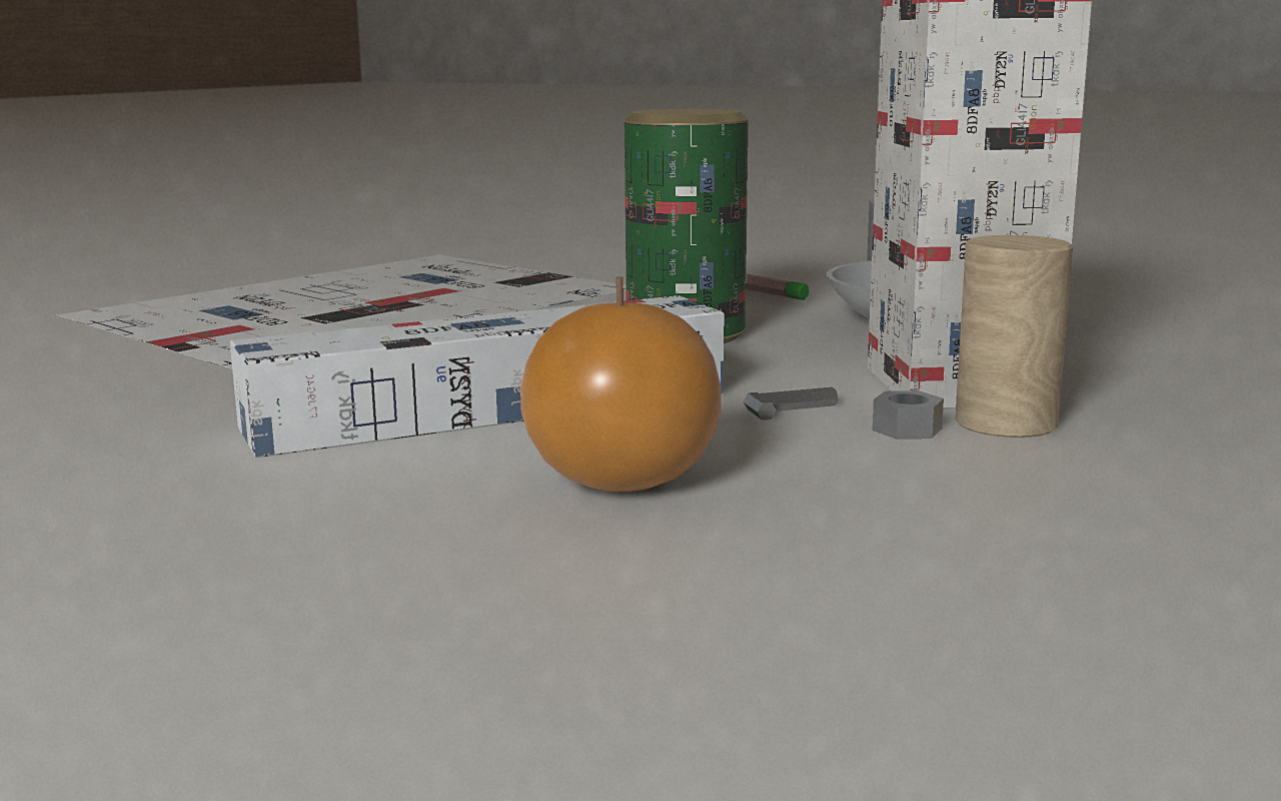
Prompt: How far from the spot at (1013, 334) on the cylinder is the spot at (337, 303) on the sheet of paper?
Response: Estimated: 452 mm.

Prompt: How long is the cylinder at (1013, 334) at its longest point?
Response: Approximately 82 mm.

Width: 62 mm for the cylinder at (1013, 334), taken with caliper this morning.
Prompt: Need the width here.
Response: The stated value is 62 mm.

